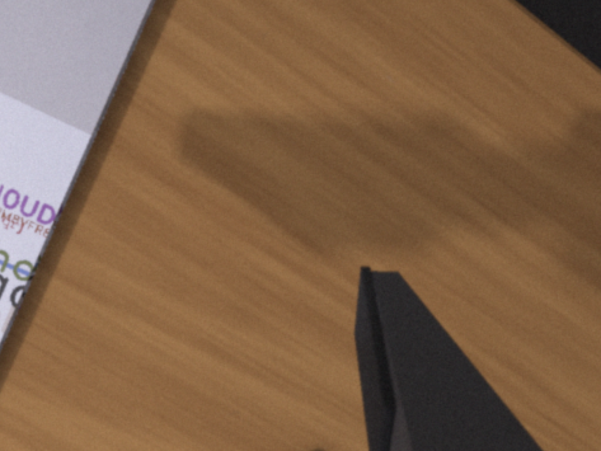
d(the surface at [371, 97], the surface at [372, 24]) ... 1 inch.
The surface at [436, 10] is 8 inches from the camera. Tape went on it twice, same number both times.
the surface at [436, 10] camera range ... 8 inches.
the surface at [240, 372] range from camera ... 9 inches.
